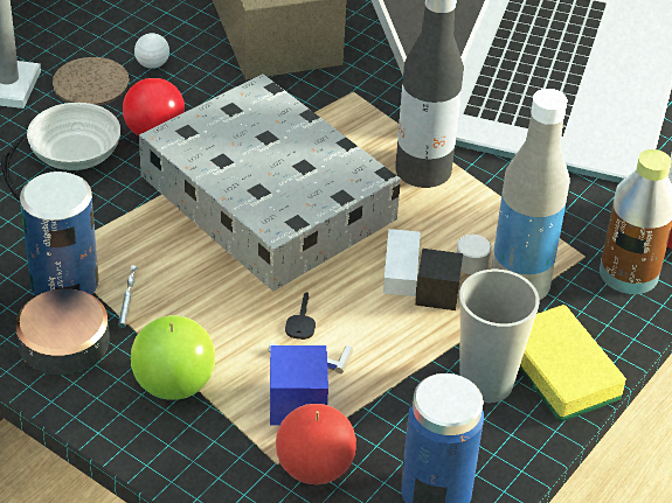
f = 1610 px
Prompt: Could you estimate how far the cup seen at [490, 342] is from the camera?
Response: The cup seen at [490, 342] sits 1.41 meters from the camera.

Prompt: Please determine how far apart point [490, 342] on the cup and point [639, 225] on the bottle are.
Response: Taking depth into account, point [490, 342] on the cup and point [639, 225] on the bottle are 0.22 meters apart.

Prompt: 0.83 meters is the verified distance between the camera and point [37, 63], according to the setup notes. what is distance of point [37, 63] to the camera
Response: The z-distance from the camera to point [37, 63] is 0.83 meters.

